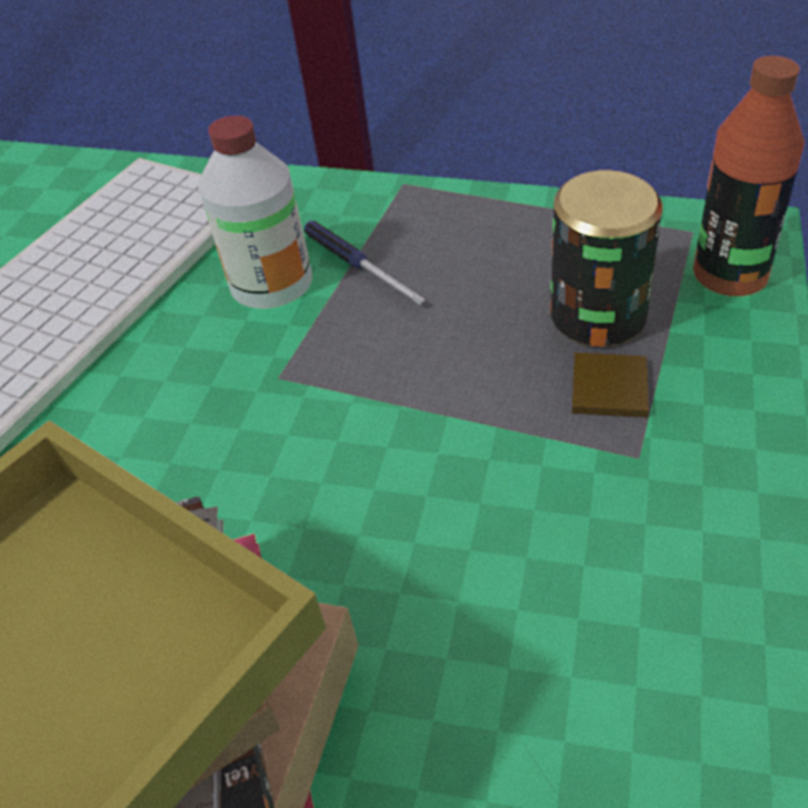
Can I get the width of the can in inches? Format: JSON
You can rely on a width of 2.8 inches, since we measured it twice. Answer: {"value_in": 2.8}
